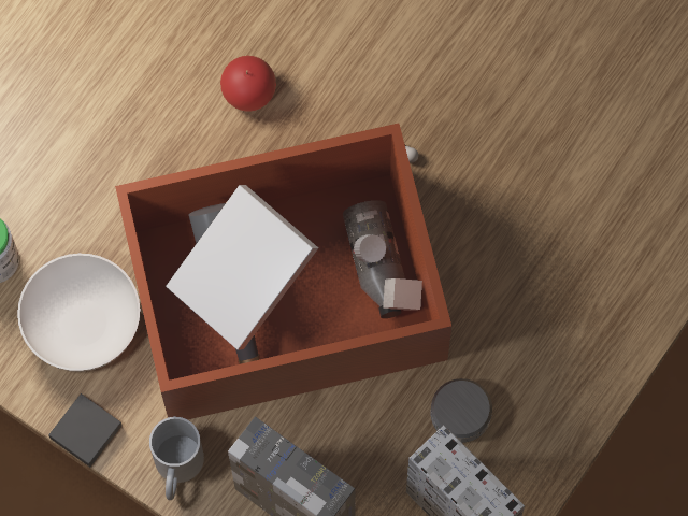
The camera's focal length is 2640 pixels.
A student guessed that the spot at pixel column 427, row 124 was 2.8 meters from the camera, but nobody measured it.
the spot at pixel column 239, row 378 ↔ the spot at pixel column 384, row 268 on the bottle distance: 0.3 meters.
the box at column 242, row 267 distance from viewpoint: 3.6 meters.
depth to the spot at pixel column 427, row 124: 3.8 meters.
